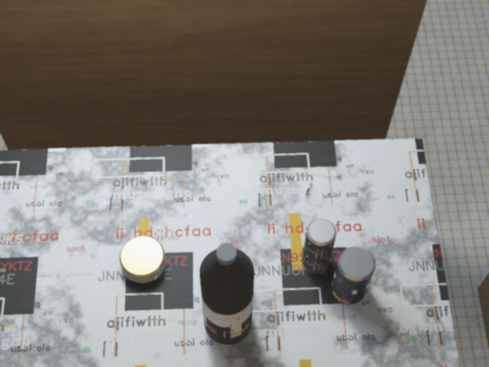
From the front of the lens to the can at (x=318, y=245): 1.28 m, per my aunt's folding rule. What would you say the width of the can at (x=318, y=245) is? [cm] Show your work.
Depth ≈ 128.0 cm, as given
Opposite edges: (304, 243), (332, 248)
Size in pixels = √((332 − 304)² + (248 − 243)²) = 28 px
Focal length ≈ 820 px
True size = depth × size in pixels ÷ focal length = 128.0 × 28 ÷ 820 = 4.4 cm
